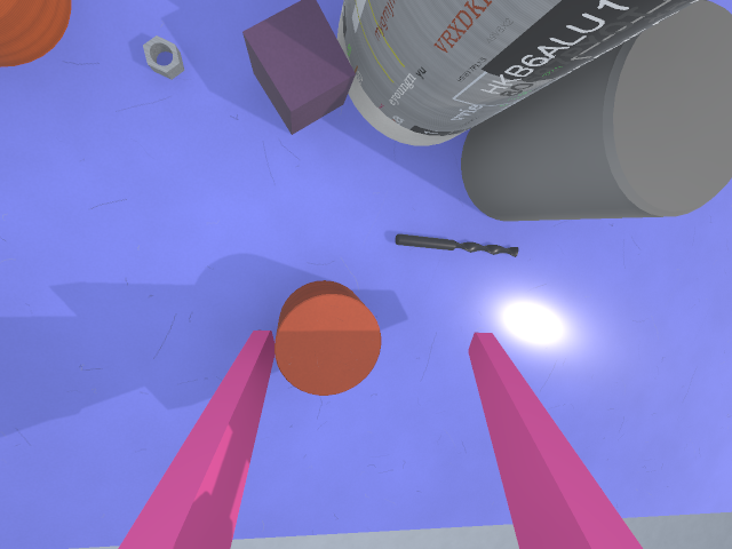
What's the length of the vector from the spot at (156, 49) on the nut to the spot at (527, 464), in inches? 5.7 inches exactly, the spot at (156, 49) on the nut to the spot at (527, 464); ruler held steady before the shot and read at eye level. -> 5.7 inches
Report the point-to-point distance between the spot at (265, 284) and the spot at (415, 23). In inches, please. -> 3.2 inches
